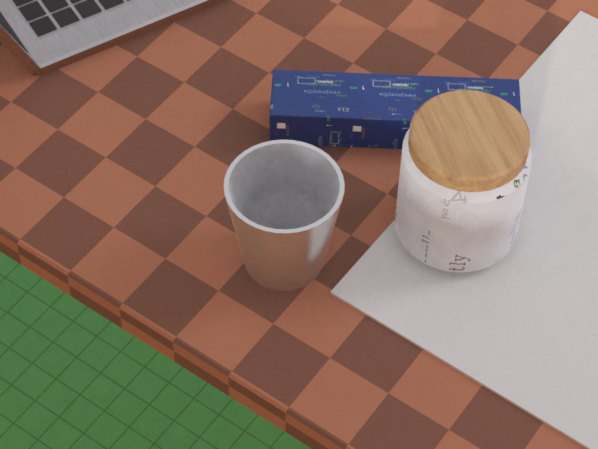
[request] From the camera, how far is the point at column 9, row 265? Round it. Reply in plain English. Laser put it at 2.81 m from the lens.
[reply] From what you told me, 2.81 m.
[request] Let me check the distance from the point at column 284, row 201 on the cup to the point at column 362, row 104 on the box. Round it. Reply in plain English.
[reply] 0.13 m
